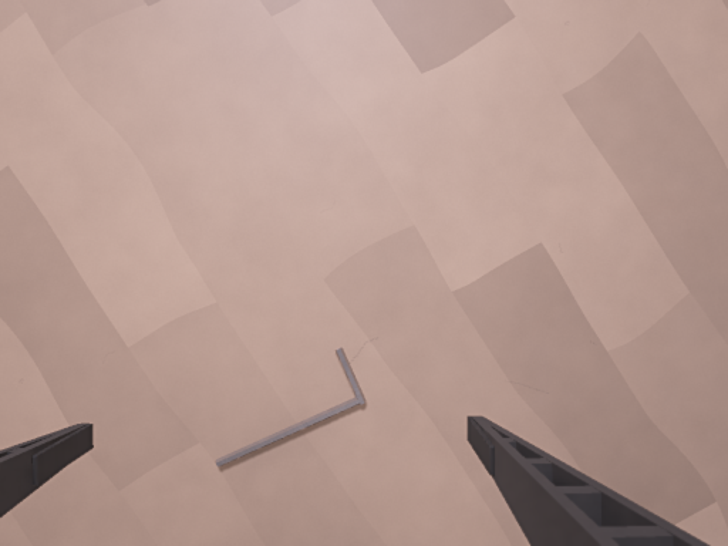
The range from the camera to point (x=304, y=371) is 22.3 centimeters.
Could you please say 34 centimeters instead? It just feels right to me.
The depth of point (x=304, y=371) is 22.3 centimeters.
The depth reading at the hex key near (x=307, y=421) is 21.9 centimeters.
